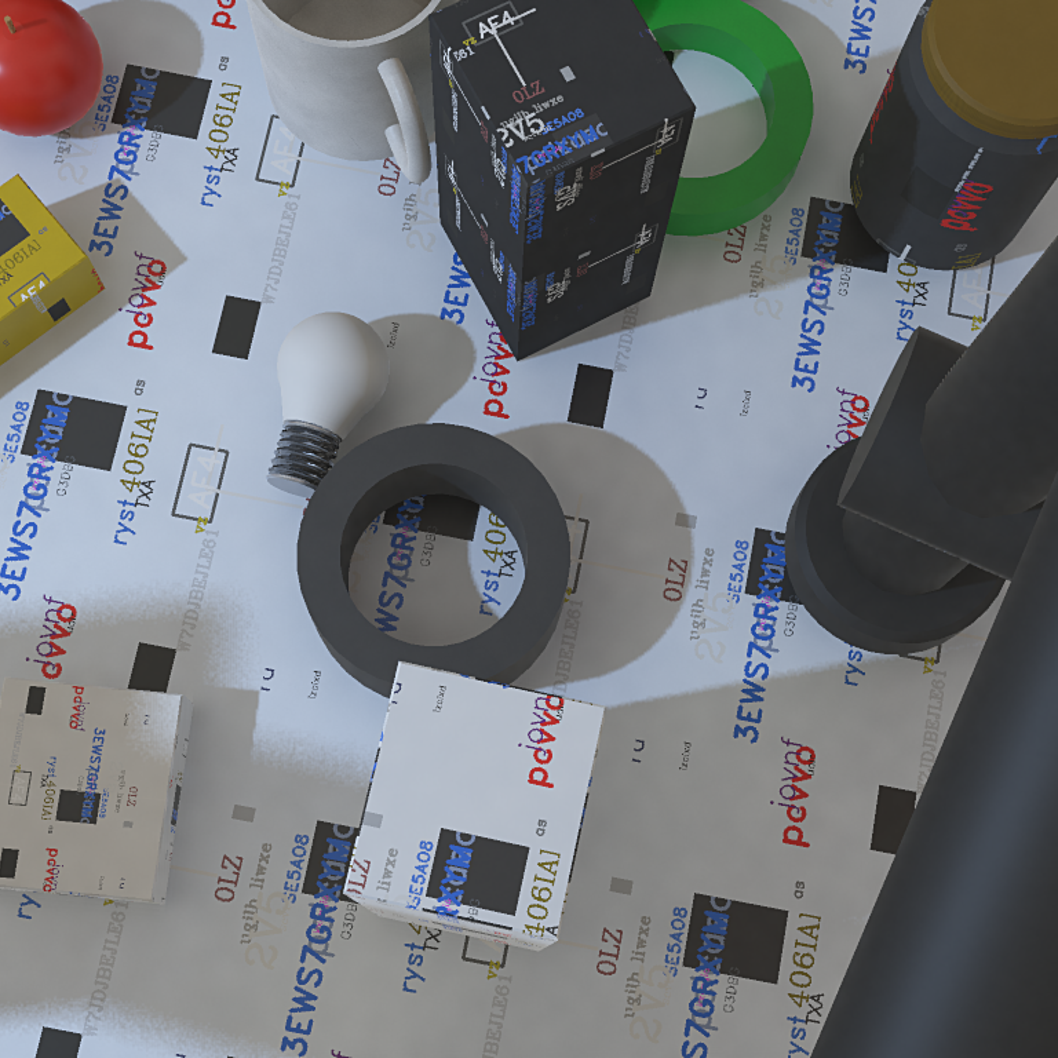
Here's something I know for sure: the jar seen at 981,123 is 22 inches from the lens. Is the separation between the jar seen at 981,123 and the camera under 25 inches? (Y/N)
Y.
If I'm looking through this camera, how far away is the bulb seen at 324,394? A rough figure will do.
About 24 inches.
